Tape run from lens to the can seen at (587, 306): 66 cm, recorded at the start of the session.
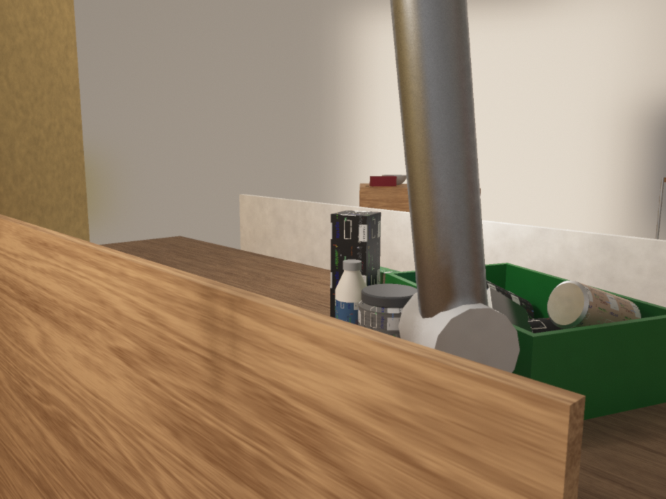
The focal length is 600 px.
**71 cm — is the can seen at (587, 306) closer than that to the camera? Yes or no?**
Yes

